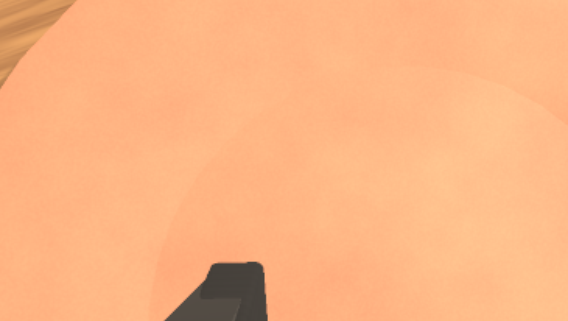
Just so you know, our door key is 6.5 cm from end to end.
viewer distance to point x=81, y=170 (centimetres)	18.6
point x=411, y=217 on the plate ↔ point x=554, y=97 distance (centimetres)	5.7
